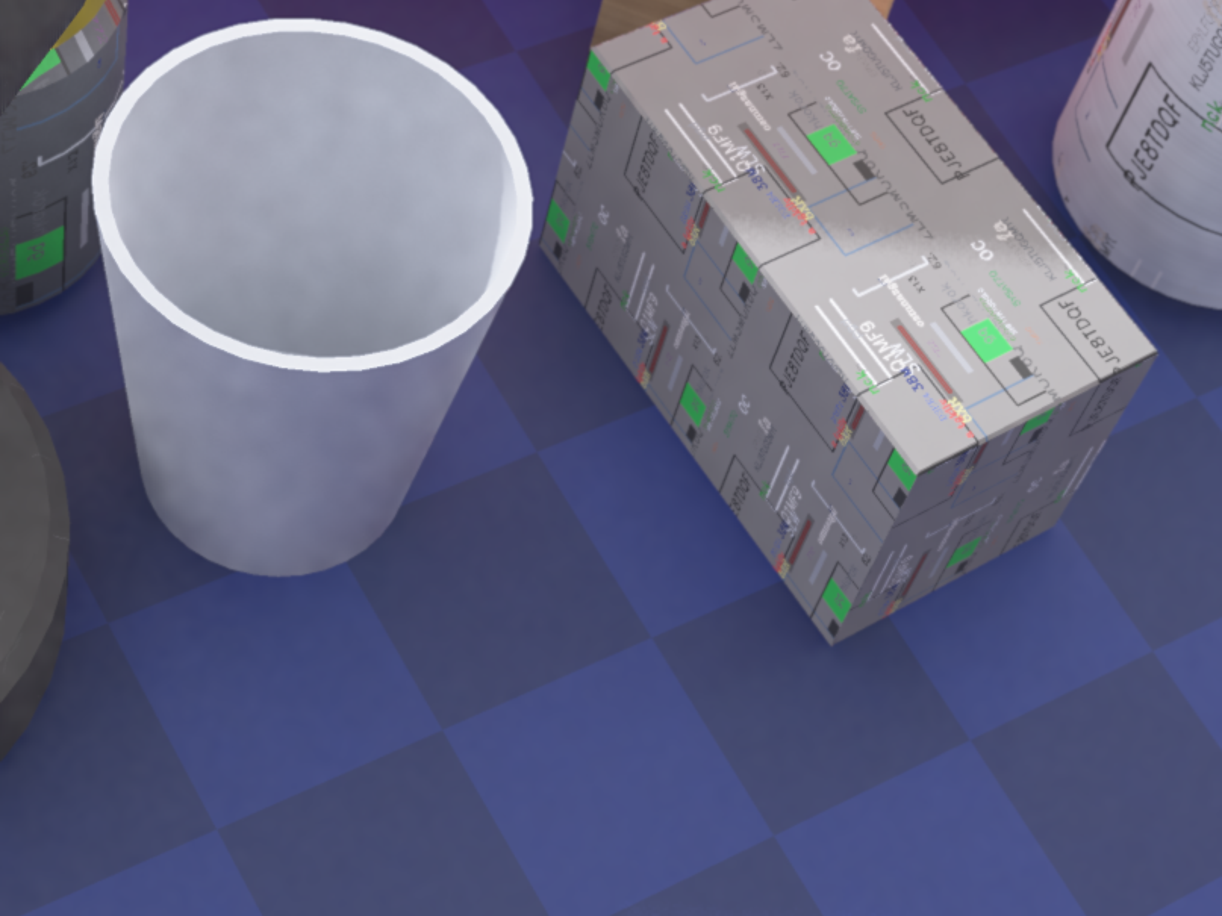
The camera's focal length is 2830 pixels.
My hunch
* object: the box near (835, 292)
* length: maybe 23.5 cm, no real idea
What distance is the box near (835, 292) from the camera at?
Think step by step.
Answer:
True size: about 14.8 cm
Edge pixels: (648, 24), (1024, 541)
Size in pixels = sqrt((1024 - 648)^2 + (541 - 24)^2) = 639 px
Distance = focal length * true size / size in pixels = 2830 * 14.8 / 639 = 65.5 cm
